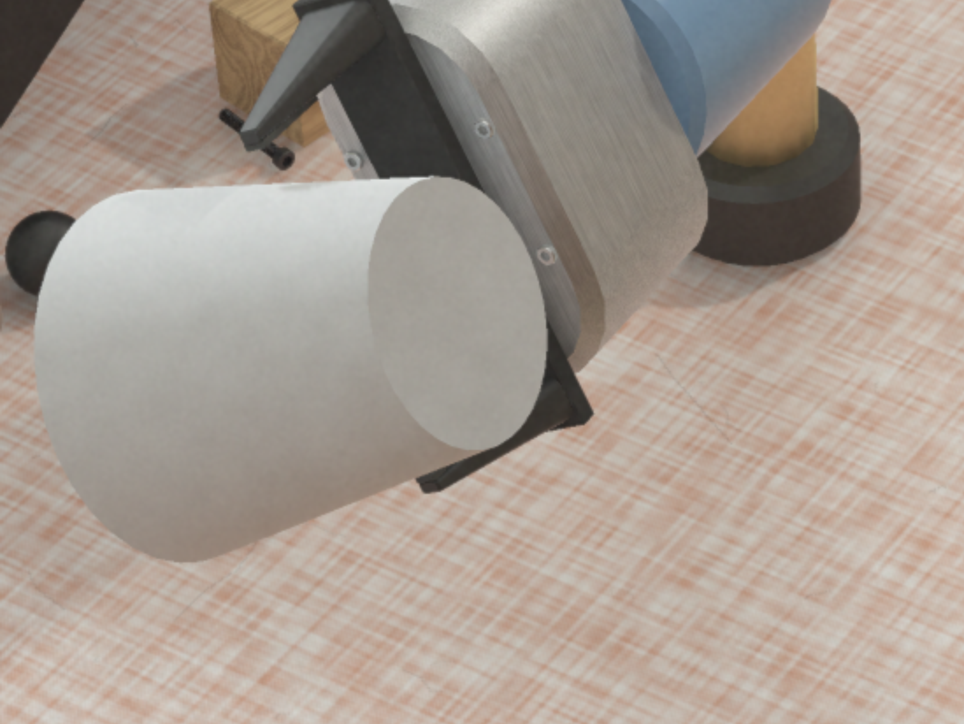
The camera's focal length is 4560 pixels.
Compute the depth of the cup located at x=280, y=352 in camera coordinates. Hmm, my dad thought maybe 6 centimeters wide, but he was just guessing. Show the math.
Real size: about 7.6 cm
Edges: (282, 183), (298, 524)
Size in the image = sqrt((298 - 282)^2 + (524 - 183)^2) = 341 px
Distance = focal length * real size / size in the image = 4560 * 7.6 / 341 = 101.6 cm
